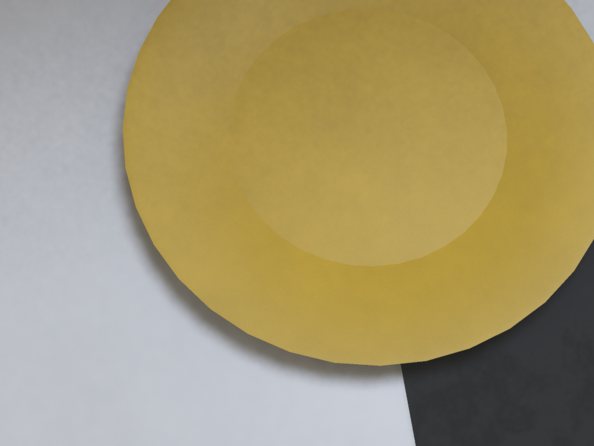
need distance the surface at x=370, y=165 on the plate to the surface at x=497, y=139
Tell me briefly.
About 6.7 cm, straight-line.
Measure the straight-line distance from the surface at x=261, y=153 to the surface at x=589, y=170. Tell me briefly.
16.6 cm
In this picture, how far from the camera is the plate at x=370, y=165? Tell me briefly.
Around 61.6 cm.
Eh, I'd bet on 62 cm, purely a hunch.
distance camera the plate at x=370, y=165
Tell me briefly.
Roughly 61.6 cm from the viewpoint.
